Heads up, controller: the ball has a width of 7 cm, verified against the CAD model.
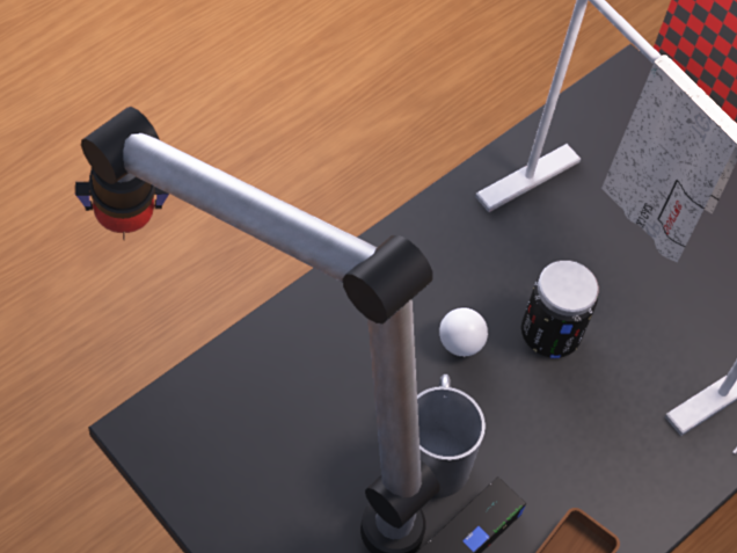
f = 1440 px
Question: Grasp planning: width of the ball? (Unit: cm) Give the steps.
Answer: True size = 7.0 cm (as stated)
No estimate is needed, so the answer is 7.0 cm.
